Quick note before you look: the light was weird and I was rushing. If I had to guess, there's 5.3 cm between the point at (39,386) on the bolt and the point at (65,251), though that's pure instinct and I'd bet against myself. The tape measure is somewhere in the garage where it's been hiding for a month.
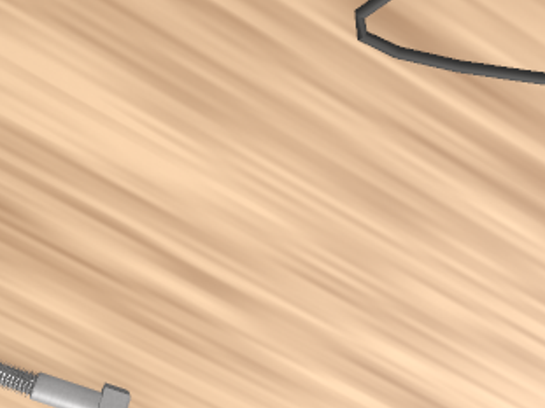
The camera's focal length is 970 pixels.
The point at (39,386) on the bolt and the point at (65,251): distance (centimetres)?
4 cm

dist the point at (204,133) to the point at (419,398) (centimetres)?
10.2 cm

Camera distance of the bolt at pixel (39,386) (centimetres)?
26.8 cm

